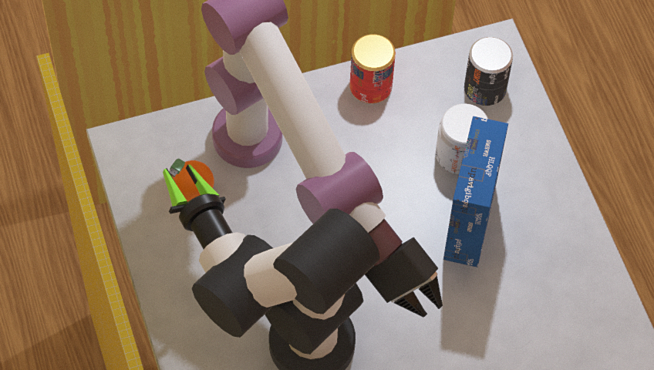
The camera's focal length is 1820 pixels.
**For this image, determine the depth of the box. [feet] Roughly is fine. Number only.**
9

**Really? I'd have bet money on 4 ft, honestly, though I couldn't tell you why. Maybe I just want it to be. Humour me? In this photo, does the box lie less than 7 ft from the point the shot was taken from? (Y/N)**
N

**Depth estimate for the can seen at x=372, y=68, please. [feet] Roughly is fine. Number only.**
10

